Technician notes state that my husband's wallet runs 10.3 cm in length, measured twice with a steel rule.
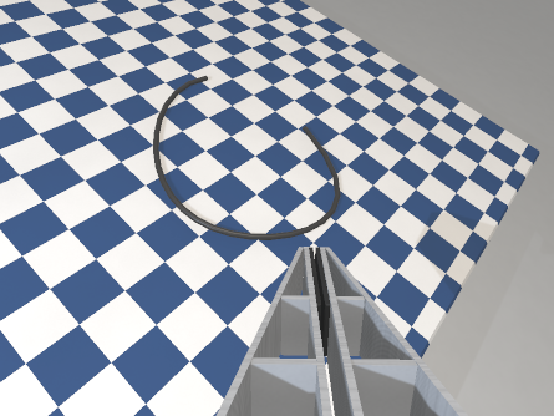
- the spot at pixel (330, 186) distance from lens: 26.4 cm
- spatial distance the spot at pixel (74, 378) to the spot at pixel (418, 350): 16.8 cm
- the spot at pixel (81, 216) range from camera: 21.2 cm
